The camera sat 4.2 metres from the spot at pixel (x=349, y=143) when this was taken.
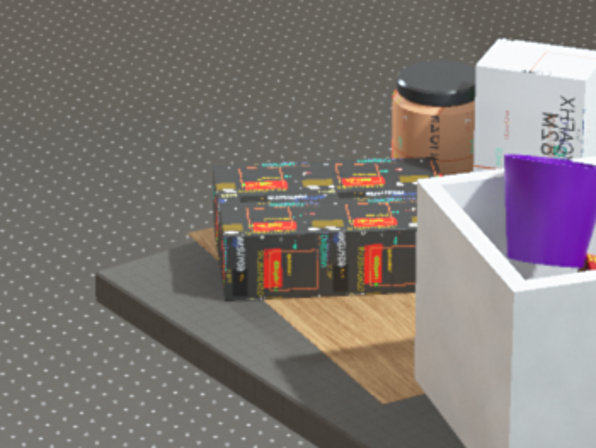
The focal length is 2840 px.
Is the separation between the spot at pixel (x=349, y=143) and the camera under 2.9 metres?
no

